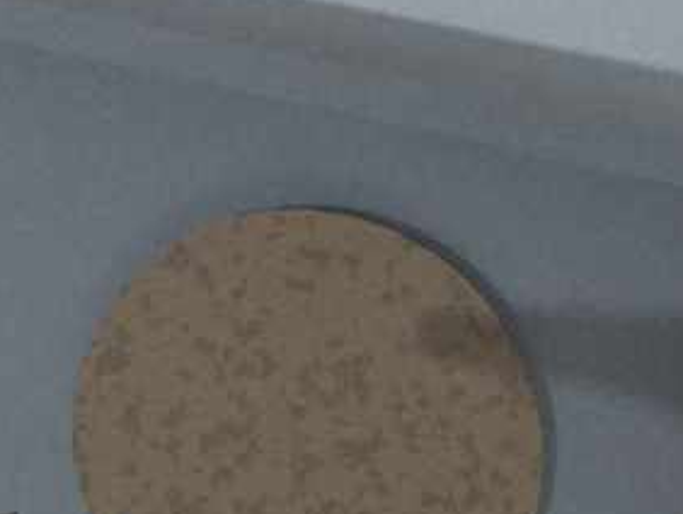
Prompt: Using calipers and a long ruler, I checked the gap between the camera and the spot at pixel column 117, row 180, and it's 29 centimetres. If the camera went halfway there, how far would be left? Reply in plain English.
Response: That comes to 14.5 centimetres.

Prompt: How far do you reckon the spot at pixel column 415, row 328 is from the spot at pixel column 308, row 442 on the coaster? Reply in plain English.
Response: It comes to 4 centimetres.

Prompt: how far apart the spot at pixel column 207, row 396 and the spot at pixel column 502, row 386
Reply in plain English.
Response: Straight line: 7.4 centimetres.

